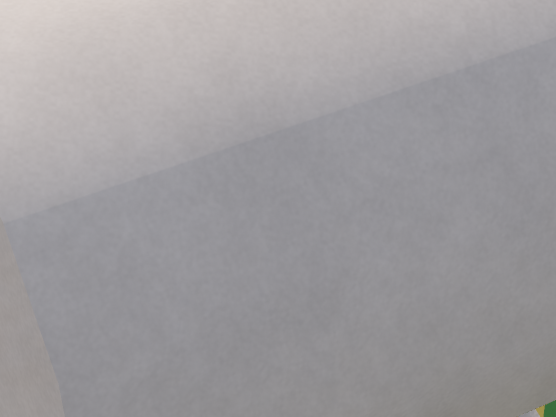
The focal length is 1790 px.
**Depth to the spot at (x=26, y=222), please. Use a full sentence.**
The distance from the camera to the spot at (x=26, y=222) is 20.5 centimetres.

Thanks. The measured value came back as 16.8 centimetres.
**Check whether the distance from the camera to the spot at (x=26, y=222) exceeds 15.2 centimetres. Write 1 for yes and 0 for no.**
1

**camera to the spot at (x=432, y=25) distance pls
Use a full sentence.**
The distance from the camera to the spot at (x=432, y=25) is 19.1 centimetres.

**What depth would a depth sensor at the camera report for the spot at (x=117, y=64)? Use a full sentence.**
The spot at (x=117, y=64) is at a depth of 17.9 centimetres.

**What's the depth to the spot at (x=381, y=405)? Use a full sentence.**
The distance from the camera to the spot at (x=381, y=405) is 19 centimetres.

